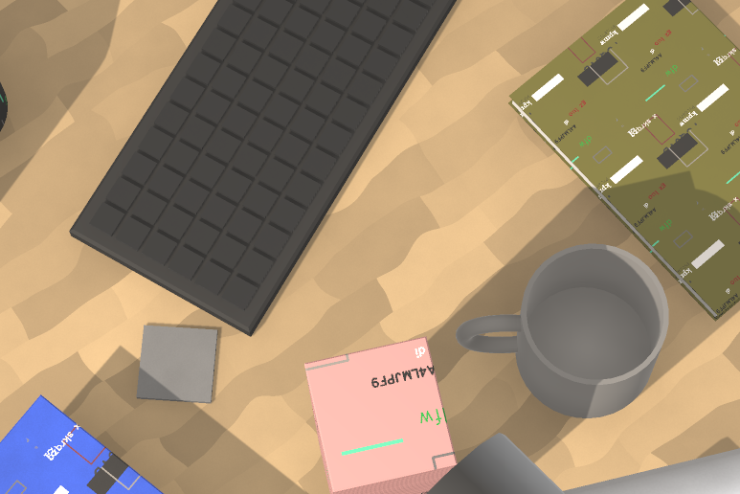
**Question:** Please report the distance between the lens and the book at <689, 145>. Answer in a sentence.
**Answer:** The range from the camera to the book at <689, 145> is 1396 millimeters.

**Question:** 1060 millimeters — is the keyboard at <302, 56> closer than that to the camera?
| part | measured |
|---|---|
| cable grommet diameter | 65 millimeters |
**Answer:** No

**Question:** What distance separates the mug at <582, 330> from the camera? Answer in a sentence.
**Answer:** The camera is separated from the mug at <582, 330> by 1371 millimeters.

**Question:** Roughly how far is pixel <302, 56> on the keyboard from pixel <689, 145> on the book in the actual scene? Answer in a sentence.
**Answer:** Between pixel <302, 56> on the keyboard and pixel <689, 145> on the book, the distance is 245 millimeters.

